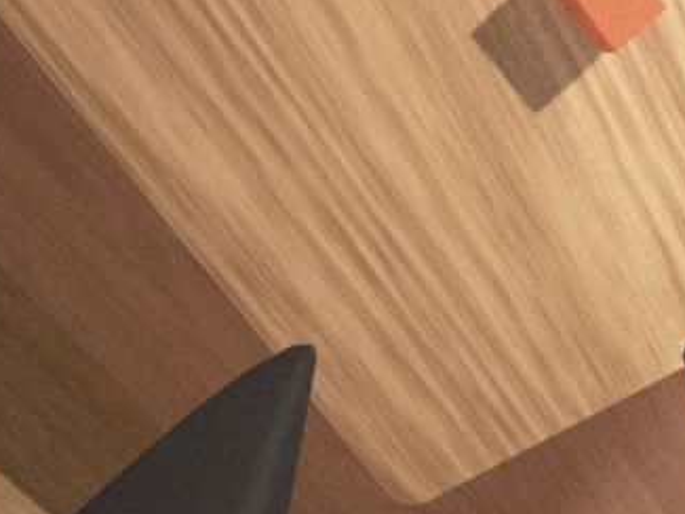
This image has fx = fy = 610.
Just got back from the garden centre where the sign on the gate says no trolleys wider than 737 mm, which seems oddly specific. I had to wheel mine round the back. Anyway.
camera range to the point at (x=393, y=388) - 346 mm
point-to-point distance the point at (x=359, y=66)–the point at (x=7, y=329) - 449 mm
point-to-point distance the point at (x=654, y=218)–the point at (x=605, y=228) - 26 mm
